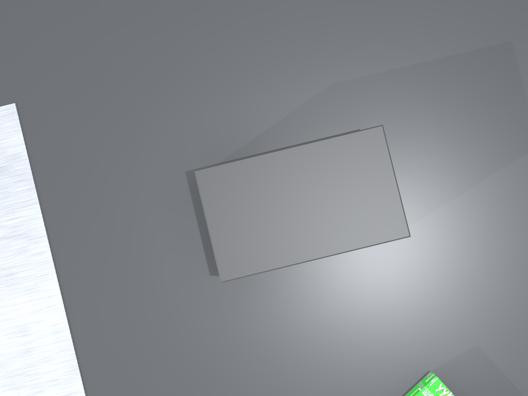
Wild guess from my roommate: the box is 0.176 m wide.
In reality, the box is 0.07 m wide.
